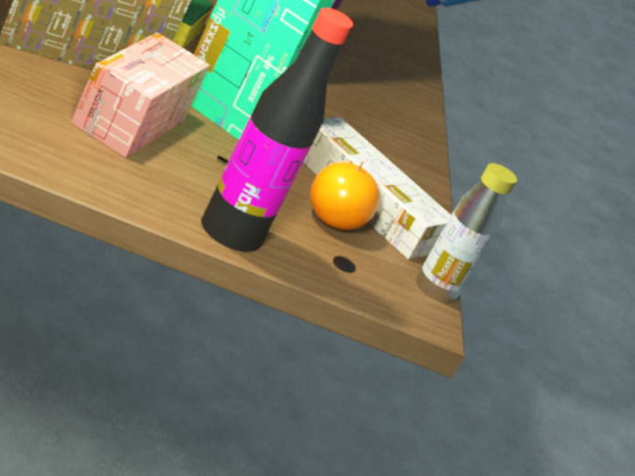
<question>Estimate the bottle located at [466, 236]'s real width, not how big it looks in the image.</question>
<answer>Approx. 0.04 m</answer>
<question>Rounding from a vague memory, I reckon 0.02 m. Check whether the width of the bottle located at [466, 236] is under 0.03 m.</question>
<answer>No</answer>
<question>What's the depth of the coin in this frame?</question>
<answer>Approx. 1.65 m</answer>
